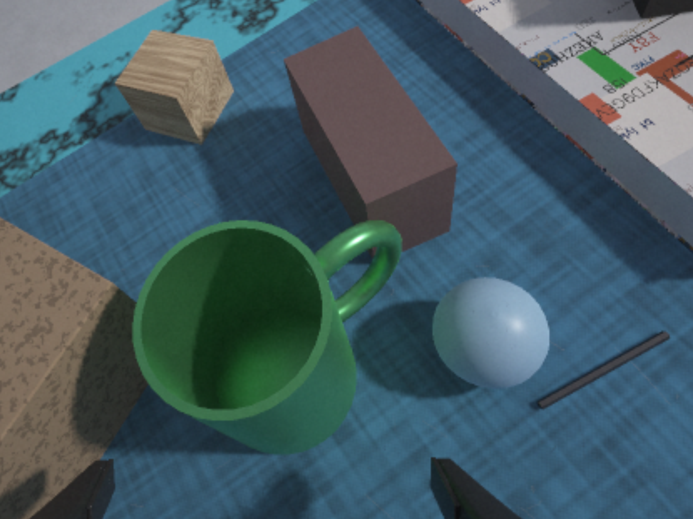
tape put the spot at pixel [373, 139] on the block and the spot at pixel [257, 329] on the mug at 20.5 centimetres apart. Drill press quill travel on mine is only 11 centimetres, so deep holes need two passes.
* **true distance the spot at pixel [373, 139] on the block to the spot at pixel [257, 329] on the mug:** 20.5 centimetres
